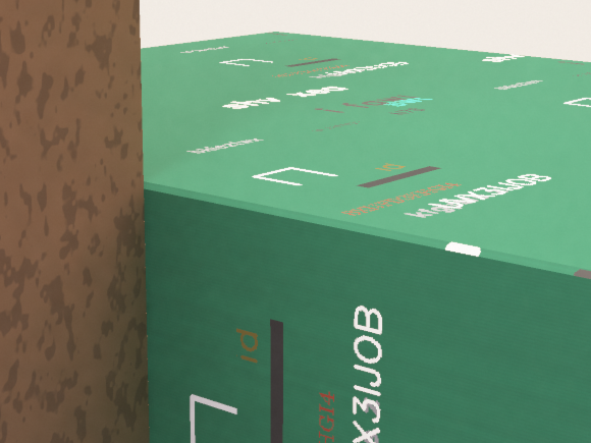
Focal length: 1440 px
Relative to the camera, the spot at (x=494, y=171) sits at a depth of 208 millimeters.
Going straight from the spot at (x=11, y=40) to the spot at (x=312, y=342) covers 54 millimeters.
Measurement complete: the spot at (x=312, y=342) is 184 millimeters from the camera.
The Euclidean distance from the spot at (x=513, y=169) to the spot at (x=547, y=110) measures 55 millimeters.
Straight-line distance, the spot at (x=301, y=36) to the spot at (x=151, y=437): 187 millimeters.
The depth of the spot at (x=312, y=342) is 184 millimeters.
